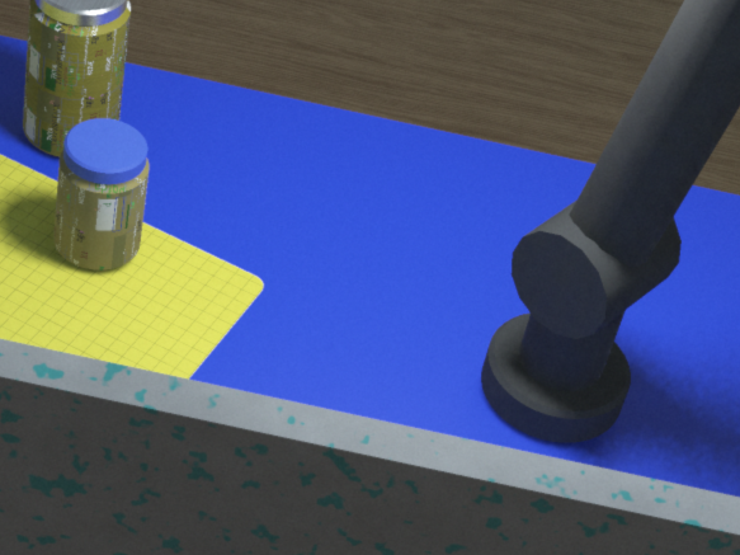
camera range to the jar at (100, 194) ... 143cm.
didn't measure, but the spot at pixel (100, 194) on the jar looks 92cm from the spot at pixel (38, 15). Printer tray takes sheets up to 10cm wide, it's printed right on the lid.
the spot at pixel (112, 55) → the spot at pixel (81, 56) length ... 3cm.
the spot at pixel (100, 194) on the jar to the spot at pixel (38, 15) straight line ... 16cm.
